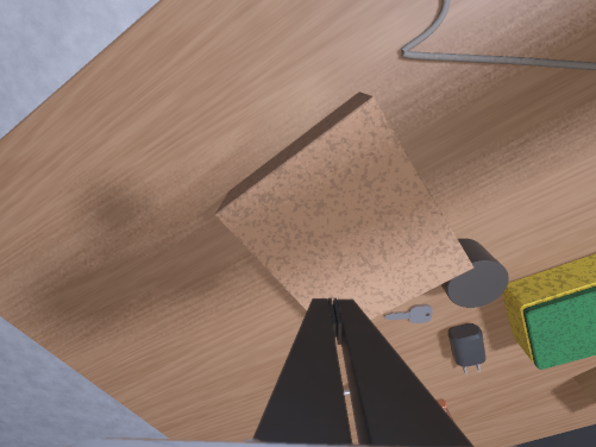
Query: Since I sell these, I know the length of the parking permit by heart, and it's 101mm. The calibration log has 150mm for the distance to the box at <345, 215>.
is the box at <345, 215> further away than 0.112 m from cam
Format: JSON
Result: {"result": true}
